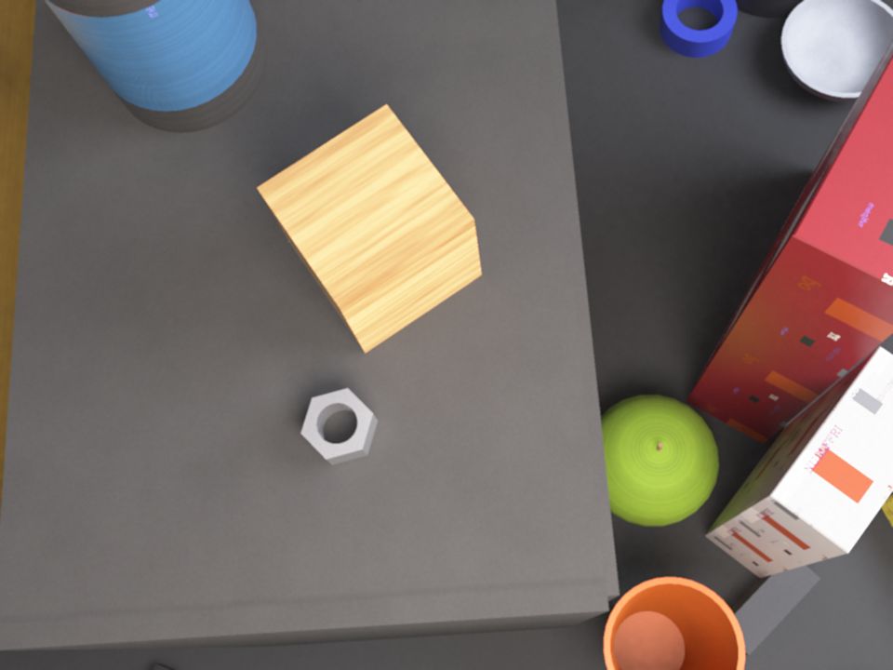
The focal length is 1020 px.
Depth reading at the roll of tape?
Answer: 687 millimeters
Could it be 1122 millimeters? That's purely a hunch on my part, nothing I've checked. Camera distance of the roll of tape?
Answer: 687 millimeters
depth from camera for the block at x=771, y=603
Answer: 569 millimeters
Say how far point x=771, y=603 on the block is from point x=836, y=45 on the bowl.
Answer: 380 millimeters
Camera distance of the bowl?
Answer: 694 millimeters
